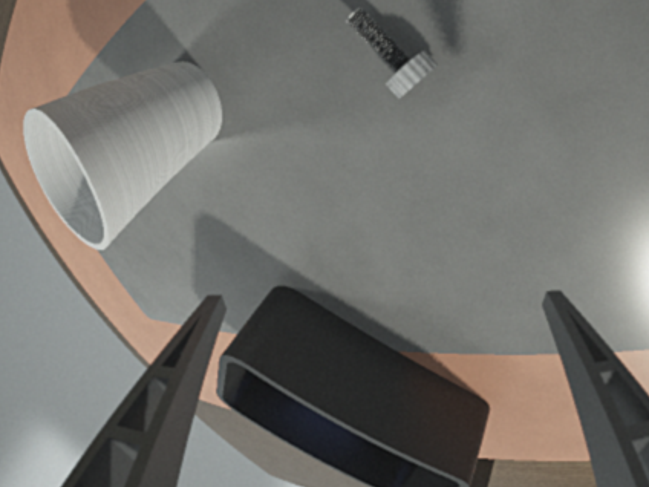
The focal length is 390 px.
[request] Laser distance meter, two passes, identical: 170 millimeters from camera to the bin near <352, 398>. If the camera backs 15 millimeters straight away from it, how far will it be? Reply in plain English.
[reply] That would be 185 millimeters.
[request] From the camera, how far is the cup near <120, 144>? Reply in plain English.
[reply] Depth: 105 millimeters.
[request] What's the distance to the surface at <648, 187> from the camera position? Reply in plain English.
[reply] 85 millimeters.
